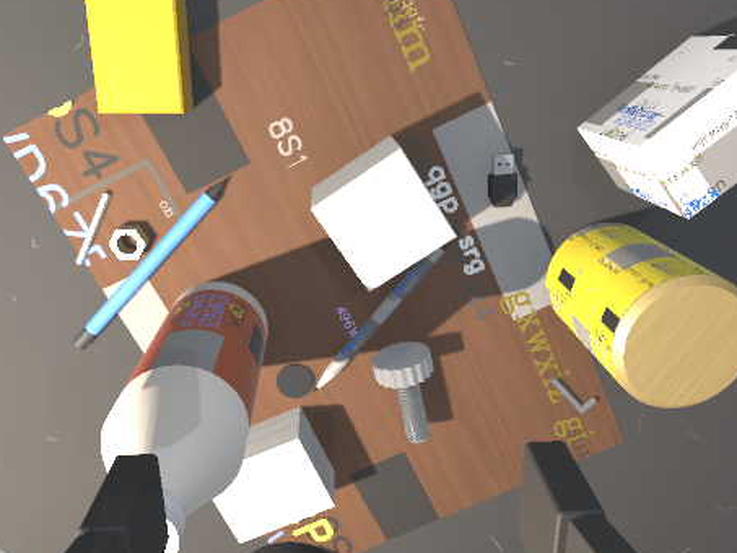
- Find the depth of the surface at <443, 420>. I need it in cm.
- 45.7 cm, roughly.
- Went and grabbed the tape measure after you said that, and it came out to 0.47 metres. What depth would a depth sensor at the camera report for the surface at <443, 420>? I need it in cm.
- Using the given value, 47 cm.
